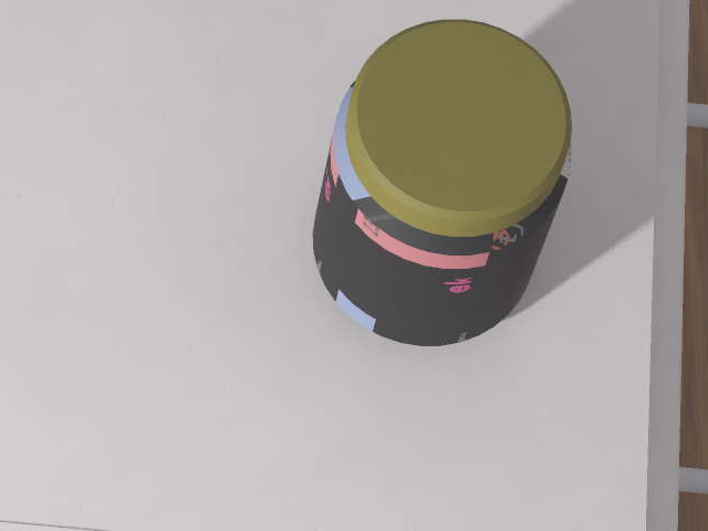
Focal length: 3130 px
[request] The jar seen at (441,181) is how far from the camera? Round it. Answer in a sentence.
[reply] Measured from the camera, the jar seen at (441,181) is 88 centimetres away.
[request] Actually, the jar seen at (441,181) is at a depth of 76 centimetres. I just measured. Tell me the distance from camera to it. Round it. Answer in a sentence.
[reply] The camera sees the jar seen at (441,181) at a depth of 76 centimetres.
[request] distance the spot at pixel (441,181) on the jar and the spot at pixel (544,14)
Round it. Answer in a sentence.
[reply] As the crow flies, the spot at pixel (441,181) on the jar to the spot at pixel (544,14) is 13 centimetres.
